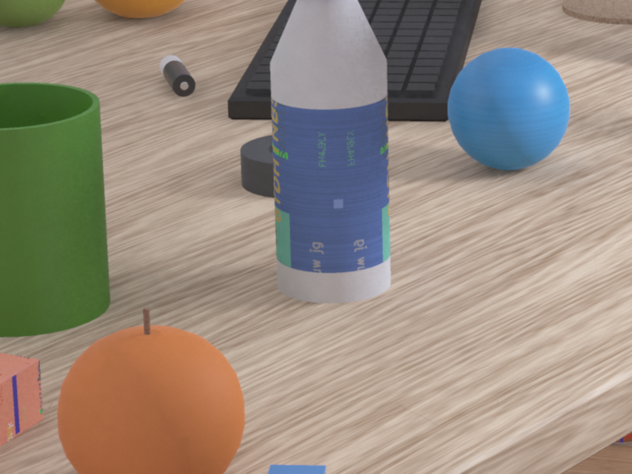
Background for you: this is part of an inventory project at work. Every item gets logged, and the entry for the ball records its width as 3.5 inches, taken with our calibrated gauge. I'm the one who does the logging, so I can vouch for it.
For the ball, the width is 3.5 inches.
